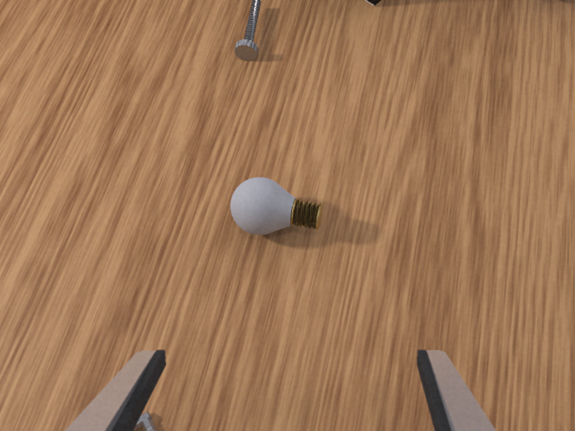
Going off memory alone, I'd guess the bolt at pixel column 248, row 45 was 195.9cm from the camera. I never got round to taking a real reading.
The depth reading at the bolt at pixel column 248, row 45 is 30.5cm.
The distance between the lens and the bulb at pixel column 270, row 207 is 24.9cm.
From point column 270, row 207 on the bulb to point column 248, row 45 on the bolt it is 10.1cm.
